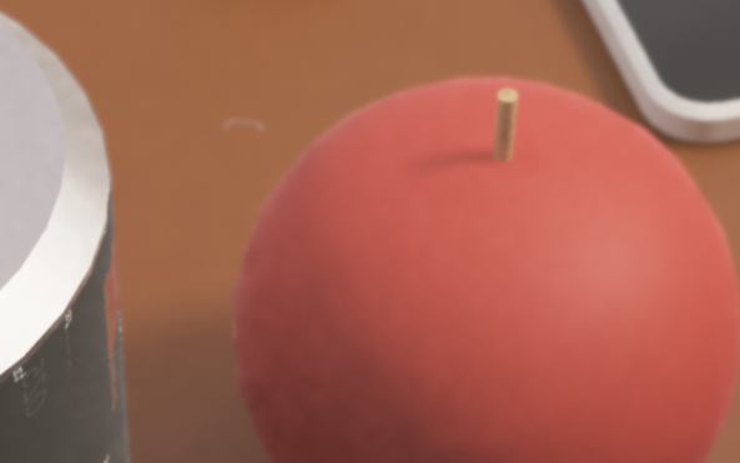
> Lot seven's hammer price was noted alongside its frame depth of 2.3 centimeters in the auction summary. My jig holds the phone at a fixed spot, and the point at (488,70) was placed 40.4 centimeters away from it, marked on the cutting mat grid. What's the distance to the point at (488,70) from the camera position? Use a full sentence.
Measured from the camera, the point at (488,70) is 40.4 centimeters away.
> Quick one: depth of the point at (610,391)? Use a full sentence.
The camera sees the point at (610,391) at a depth of 28.7 centimeters.
